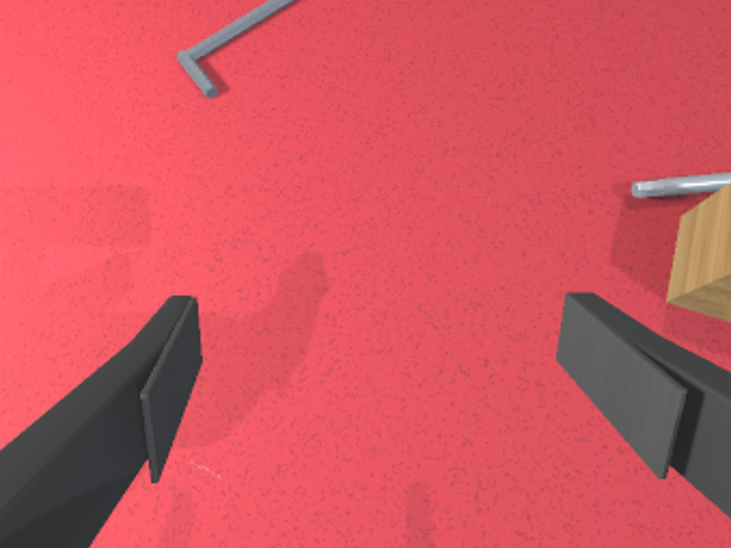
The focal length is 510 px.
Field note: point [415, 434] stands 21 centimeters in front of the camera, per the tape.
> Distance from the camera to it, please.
21 centimeters
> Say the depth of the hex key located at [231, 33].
about 26.1 centimeters
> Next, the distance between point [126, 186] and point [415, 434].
about 17.6 centimeters
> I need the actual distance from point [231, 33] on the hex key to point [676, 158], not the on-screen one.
about 22.5 centimeters
